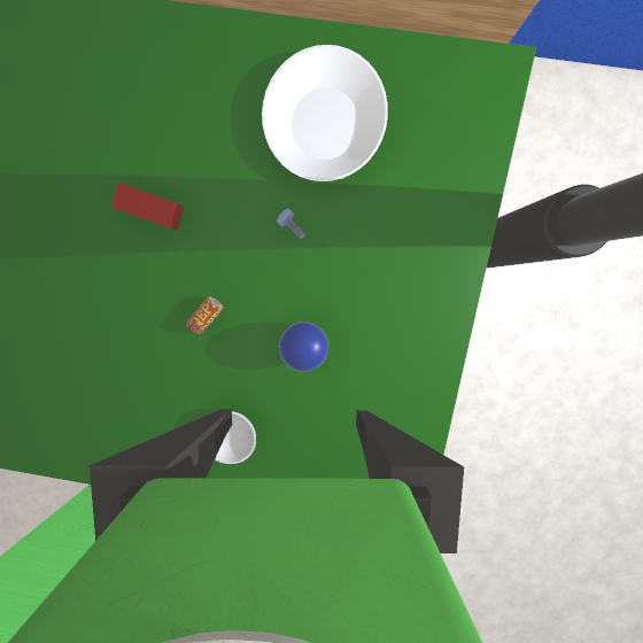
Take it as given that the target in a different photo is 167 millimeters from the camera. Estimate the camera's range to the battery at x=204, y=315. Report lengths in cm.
38.5 centimeters

